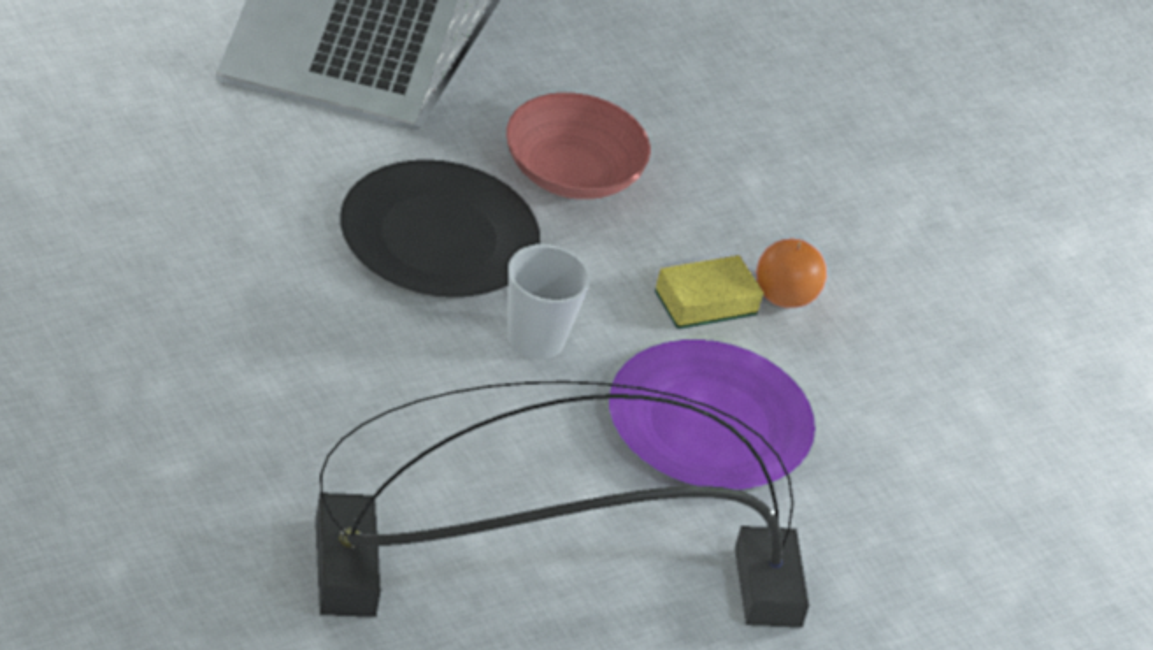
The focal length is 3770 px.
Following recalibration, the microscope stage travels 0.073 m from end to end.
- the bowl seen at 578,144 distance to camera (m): 4.22
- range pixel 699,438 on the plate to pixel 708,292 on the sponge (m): 0.19
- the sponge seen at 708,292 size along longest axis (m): 0.11
